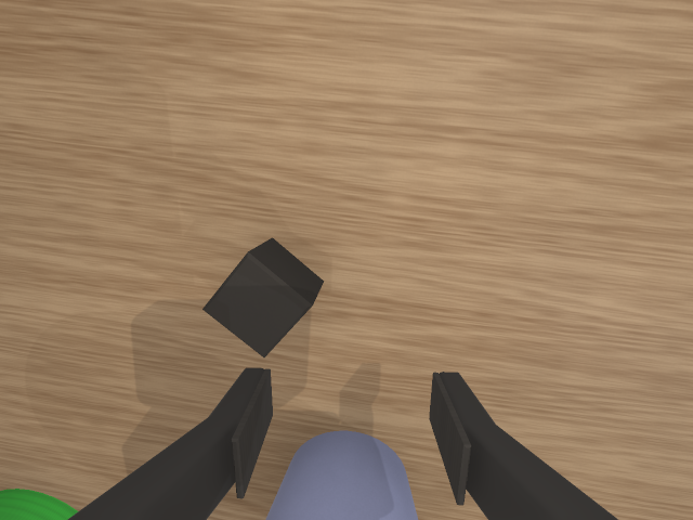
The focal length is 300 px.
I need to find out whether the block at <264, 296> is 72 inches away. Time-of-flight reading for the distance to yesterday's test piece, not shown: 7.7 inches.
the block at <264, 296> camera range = 4.2 inches.
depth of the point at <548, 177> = 4.6 inches.
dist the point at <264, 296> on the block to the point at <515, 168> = 4.2 inches.
